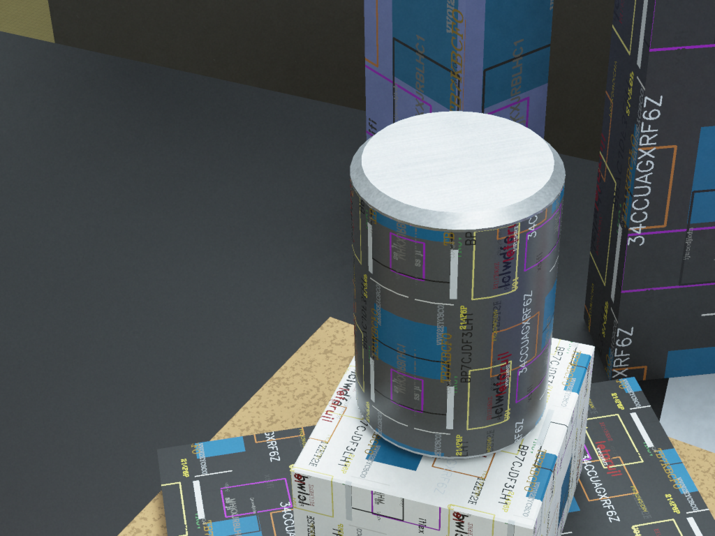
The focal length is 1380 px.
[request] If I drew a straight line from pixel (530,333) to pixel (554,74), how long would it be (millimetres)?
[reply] Approximately 783 millimetres.
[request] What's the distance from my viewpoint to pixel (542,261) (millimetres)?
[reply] Approximately 471 millimetres.
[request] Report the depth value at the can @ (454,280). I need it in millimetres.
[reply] Approximately 459 millimetres.
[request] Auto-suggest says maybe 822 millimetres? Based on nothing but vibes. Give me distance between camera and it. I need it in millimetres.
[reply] Approximately 459 millimetres.
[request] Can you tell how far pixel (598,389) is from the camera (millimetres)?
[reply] Approximately 650 millimetres.
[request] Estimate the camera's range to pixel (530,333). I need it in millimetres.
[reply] Approximately 485 millimetres.
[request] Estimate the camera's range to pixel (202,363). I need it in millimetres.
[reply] Approximately 788 millimetres.
